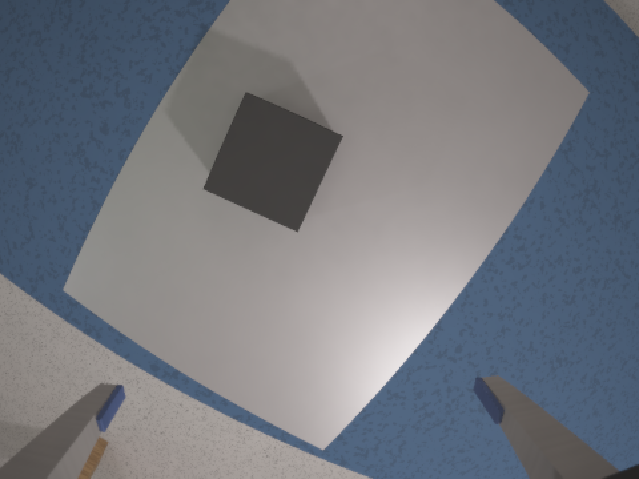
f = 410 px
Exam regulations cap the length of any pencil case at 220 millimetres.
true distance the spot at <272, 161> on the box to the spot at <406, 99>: 127 millimetres
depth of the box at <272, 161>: 275 millimetres
